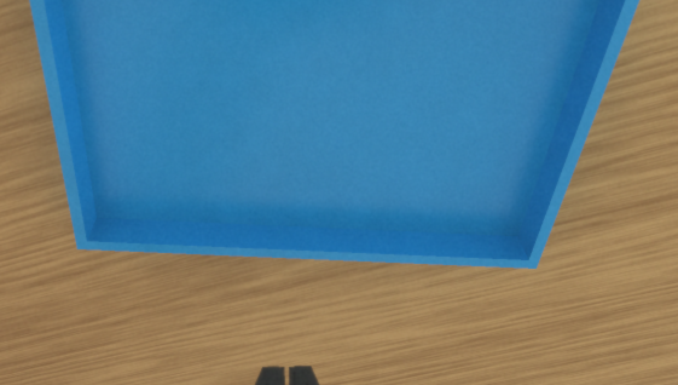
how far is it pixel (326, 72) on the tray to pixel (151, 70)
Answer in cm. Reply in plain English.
Roughly 5.9 cm in a straight line.

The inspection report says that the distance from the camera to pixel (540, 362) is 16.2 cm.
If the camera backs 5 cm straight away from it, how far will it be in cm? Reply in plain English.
That comes to 21.2 cm.

